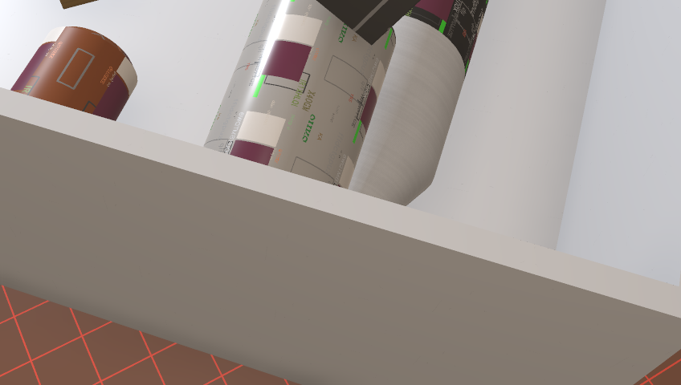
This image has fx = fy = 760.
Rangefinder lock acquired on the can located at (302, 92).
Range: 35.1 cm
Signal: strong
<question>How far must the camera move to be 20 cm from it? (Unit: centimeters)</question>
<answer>It works out to 15.1 cm.</answer>
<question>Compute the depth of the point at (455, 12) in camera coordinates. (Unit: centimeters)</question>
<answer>47.2 cm from the camera.</answer>
